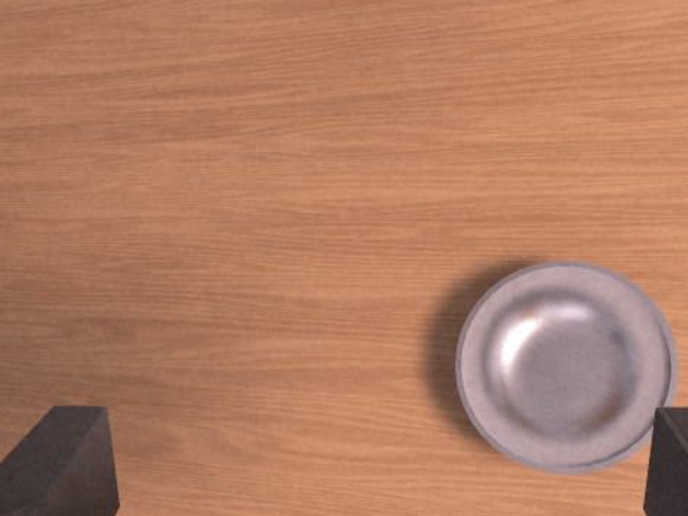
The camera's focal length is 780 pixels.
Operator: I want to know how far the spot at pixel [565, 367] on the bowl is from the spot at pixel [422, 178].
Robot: 135 millimetres
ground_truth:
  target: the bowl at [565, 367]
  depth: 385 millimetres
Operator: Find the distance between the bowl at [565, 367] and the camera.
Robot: 385 millimetres
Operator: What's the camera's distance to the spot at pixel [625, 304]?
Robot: 372 millimetres
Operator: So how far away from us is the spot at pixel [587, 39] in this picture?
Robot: 444 millimetres
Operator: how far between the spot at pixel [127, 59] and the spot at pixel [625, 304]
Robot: 376 millimetres
